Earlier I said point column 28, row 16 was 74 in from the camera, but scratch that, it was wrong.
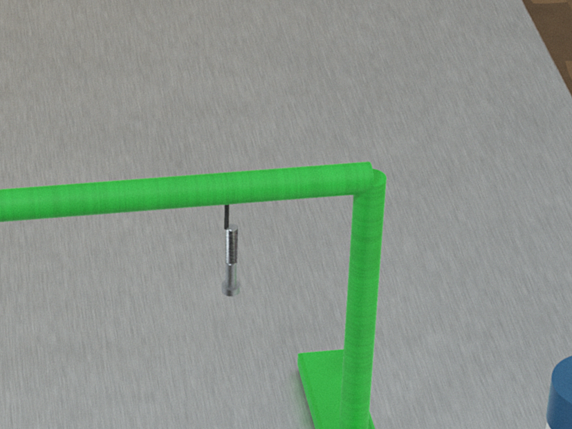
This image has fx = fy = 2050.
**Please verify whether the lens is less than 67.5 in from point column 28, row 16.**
yes

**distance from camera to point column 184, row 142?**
Depth: 52.8 in.

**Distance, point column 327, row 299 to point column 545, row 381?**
I get 5.5 in.

